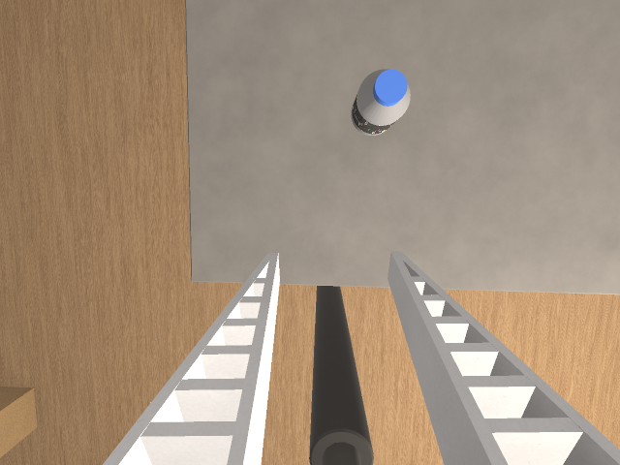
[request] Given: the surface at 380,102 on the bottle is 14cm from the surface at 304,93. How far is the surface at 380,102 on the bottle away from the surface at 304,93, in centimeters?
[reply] 14 centimeters.
